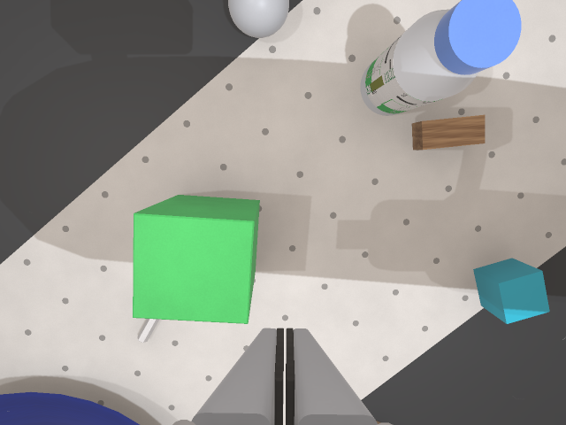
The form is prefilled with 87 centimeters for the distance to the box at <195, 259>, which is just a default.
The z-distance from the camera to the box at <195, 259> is 19 centimeters.
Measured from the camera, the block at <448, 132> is 25 centimeters away.
